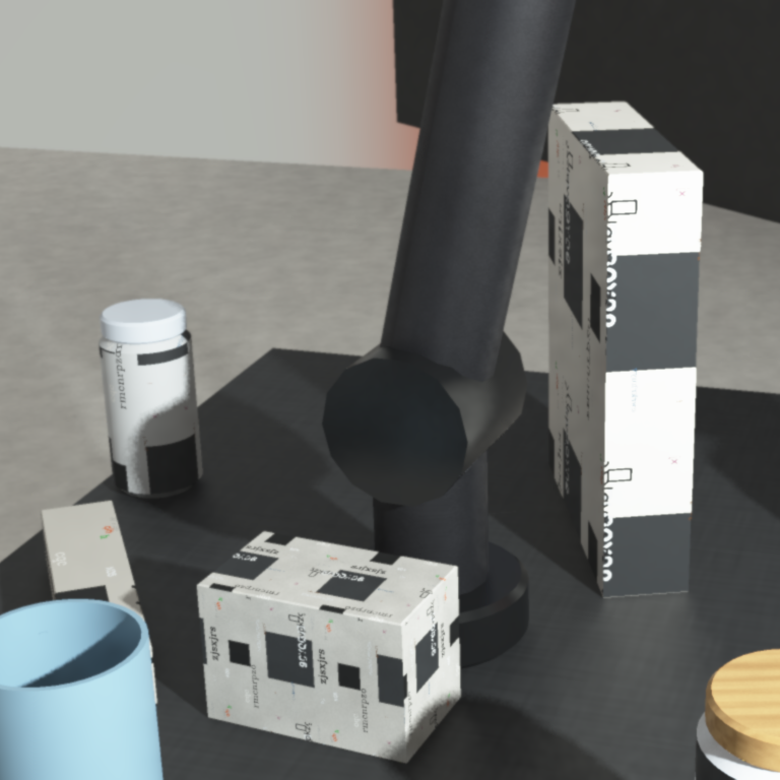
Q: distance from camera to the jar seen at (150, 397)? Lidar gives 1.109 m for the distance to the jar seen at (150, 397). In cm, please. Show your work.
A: Depth = 110.9 cm (from the question)
There's nothing to calculate: the depth is 110.9 cm.
